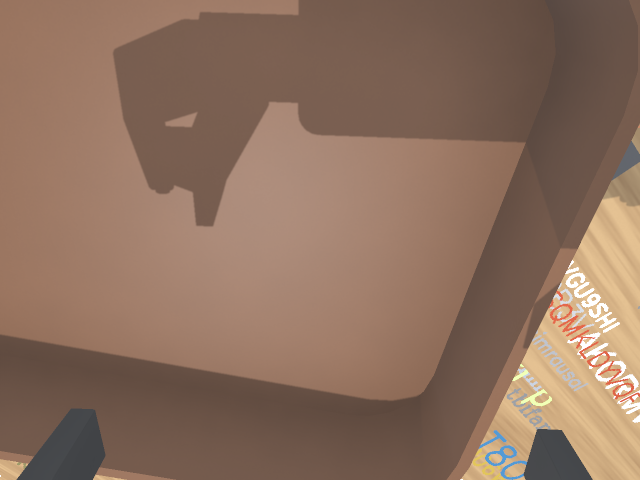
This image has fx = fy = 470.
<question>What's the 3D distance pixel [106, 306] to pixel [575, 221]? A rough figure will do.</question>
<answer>0.18 m.</answer>
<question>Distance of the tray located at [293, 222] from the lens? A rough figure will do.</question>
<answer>0.18 m.</answer>
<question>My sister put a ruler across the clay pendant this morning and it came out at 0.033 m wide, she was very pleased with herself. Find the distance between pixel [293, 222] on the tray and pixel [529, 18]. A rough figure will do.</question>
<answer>0.1 m.</answer>
